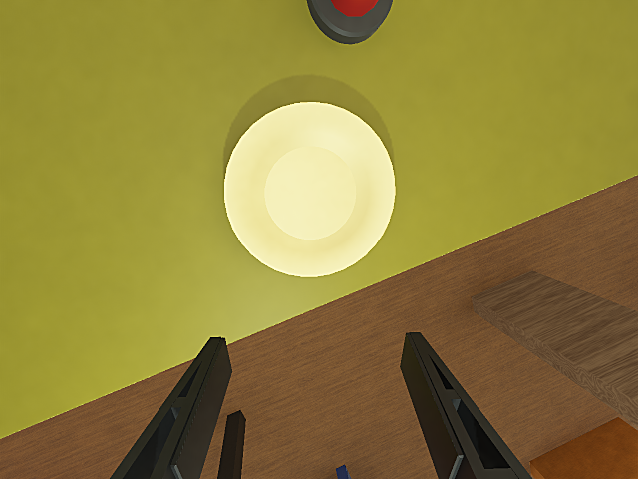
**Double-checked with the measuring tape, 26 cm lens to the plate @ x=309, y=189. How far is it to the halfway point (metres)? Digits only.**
0.13

